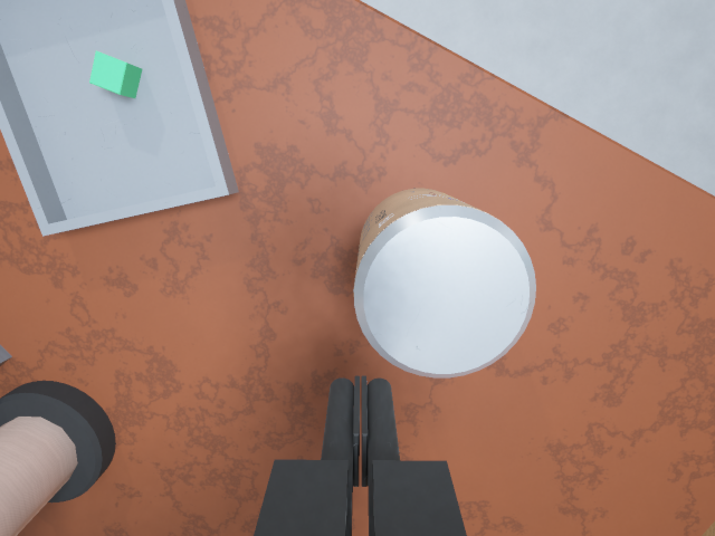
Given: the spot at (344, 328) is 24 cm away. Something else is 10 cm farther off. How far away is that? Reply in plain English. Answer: That would be 34 cm.
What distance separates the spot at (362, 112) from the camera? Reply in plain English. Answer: That's 21 cm.
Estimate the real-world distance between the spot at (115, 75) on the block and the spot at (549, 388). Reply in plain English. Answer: I get 27 cm.
